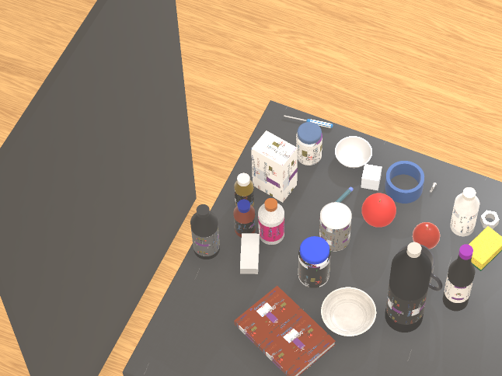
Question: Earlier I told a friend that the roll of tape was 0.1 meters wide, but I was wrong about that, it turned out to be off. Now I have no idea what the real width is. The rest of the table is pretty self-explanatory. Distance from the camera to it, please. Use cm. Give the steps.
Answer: Real size ~ 9.2 cm
Opposite edges: (385, 180), (423, 184)
Size in the image = sqrt((423 - 385)**2 + (184 - 180)**2) = 38 px
Focal length ~ 1380 px
Distance = focal length * real size / size in the image = 1380 * 9.2 / 38 = 334.1 cm
